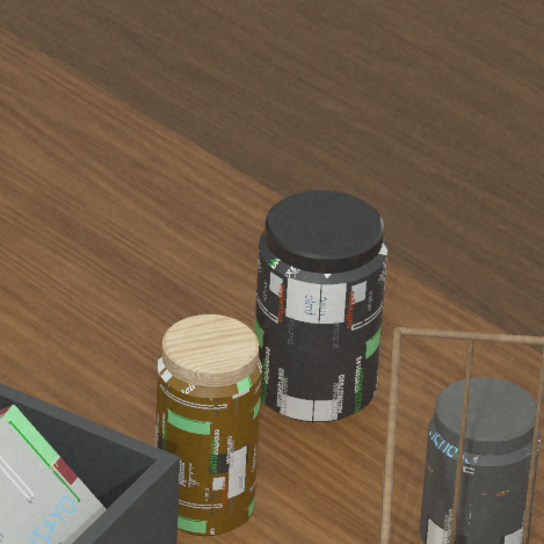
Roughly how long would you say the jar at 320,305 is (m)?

Maybe 0.16 meters.

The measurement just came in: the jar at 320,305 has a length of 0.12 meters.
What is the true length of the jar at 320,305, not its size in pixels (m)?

Based on your figure, 0.12 meters.

